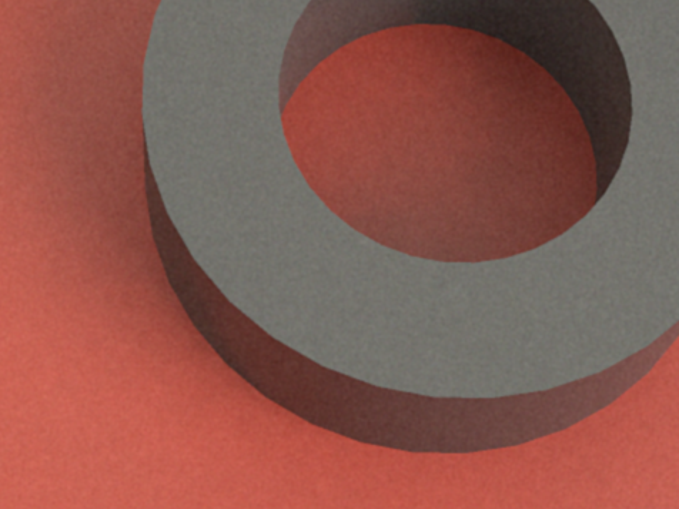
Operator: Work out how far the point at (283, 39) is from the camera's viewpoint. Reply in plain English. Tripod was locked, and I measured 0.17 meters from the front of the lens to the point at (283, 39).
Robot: In camera coordinates, the point at (283, 39) has a depth of 0.17 meters.
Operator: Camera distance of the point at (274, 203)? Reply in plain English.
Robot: Along the camera's viewing axis, the point at (274, 203) is 0.166 meters out.
